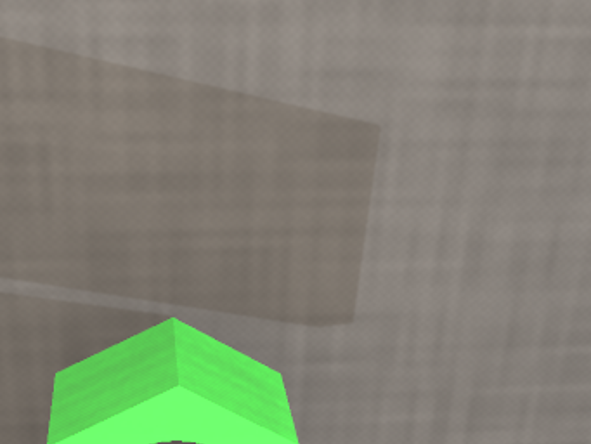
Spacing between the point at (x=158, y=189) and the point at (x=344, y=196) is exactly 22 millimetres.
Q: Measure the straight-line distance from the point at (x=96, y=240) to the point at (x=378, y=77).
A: 38 millimetres
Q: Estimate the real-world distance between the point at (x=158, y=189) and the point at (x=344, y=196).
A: 22 millimetres
